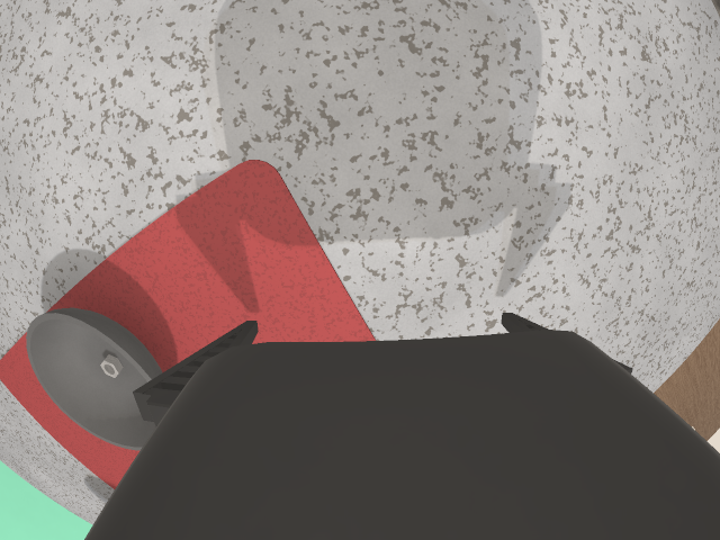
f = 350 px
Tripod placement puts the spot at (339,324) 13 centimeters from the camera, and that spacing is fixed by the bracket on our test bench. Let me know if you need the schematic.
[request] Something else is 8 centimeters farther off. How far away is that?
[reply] That comes to 21 centimeters.
